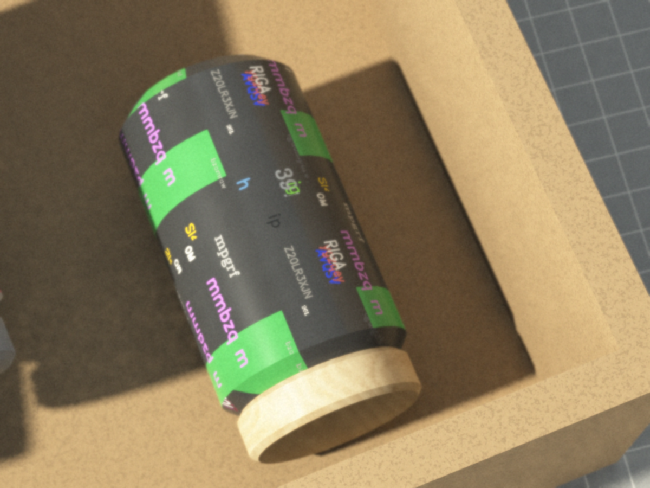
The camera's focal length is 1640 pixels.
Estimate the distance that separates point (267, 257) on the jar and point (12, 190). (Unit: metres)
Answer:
0.122 meters.
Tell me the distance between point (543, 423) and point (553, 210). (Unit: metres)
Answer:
0.06 meters.
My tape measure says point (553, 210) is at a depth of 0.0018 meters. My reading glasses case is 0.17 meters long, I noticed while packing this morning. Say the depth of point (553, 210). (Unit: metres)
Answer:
0.0018 meters can't be right. It looks like about 0.453 meters.
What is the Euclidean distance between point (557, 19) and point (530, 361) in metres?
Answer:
0.131 meters.
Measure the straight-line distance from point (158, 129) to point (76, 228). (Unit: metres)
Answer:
0.069 meters.
